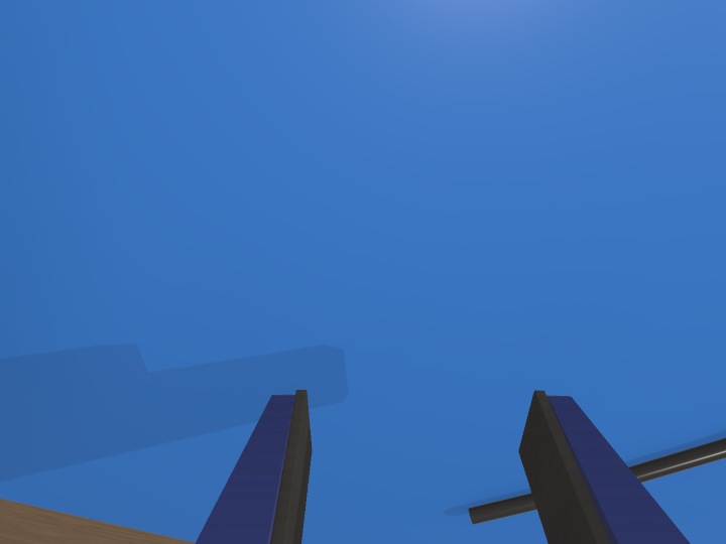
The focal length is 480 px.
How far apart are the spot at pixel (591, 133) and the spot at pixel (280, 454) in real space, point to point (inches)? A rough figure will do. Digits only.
3
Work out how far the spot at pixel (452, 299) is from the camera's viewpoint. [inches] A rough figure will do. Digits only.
4
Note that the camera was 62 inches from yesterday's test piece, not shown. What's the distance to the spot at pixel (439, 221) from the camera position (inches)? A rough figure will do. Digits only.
4
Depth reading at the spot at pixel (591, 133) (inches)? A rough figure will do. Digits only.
3
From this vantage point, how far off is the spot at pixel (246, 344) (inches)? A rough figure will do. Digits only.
4
